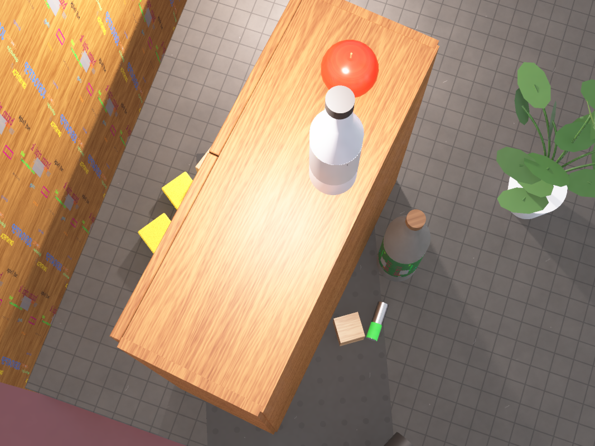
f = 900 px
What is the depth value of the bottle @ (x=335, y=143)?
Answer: approx. 96.9 cm
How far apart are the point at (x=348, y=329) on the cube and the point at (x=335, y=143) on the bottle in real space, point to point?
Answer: approx. 70 cm
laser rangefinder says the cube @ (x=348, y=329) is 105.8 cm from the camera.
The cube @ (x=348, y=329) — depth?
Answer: 105.8 cm
